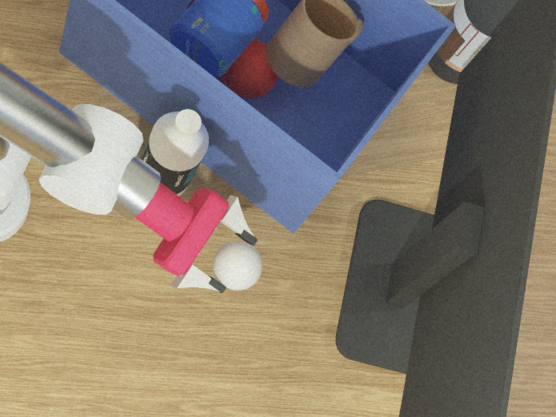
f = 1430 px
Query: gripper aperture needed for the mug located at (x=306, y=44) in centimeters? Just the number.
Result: 8
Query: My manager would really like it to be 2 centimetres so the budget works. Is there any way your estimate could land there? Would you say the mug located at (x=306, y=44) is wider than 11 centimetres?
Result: no
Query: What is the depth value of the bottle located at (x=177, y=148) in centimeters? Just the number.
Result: 168
